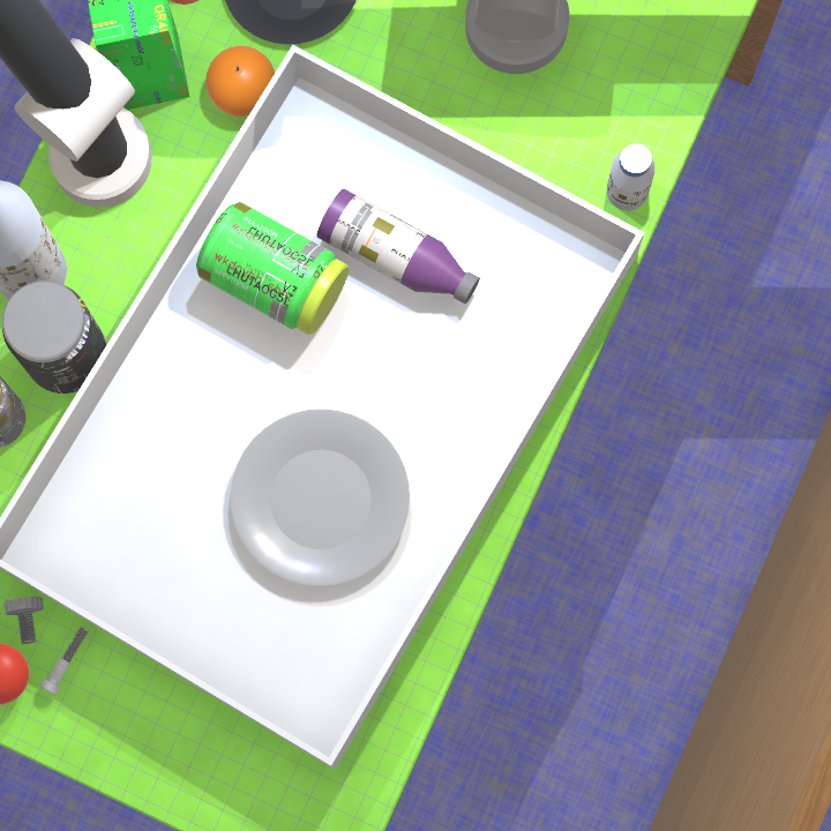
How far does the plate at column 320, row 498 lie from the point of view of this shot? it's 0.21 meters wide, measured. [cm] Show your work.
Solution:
Physical size = 21.0 cm (your figure)
Opposite edges: (231, 497), (409, 497)
Apparent size = 409 - 231 = 178 px
Focal length: about 2260 px
Depth = focal length * physical size / apparent size = 2260 * 21.0 / 178 = 266.6 cm
